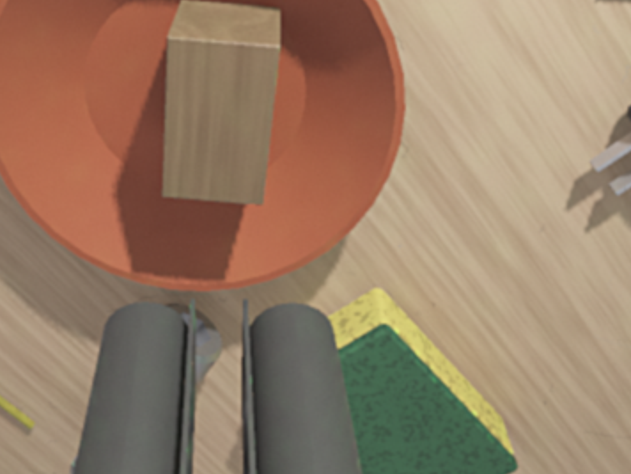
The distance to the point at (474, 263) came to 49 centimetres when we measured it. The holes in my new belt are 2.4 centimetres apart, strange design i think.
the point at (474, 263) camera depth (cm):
49
